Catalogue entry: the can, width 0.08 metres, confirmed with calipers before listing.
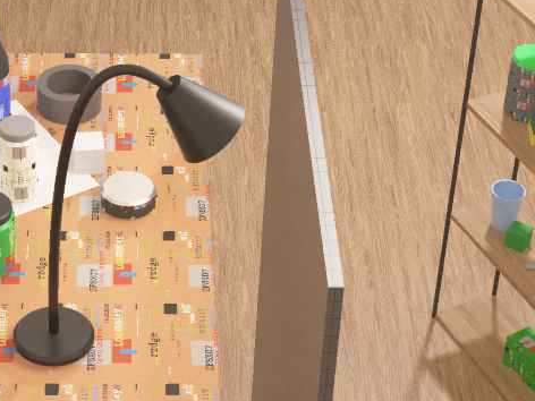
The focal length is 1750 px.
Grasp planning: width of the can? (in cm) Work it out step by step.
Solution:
Actual size = 8.0 cm (as stated)
No estimate is needed, so the answer is 8.0 cm.
